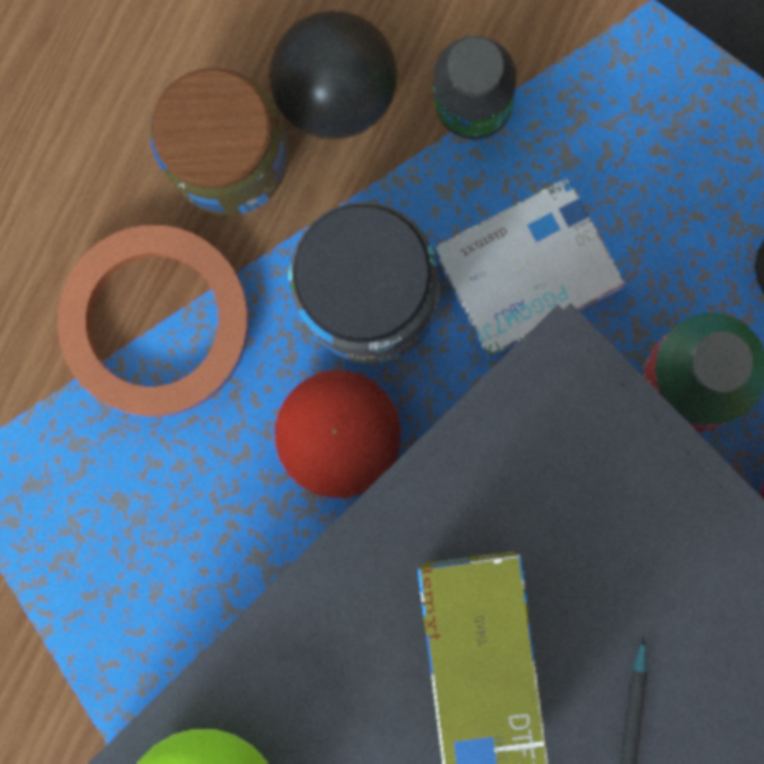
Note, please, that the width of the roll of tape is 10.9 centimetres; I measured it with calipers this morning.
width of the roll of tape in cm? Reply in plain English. Width-wise, the roll of tape comes in at 10.9 centimetres.
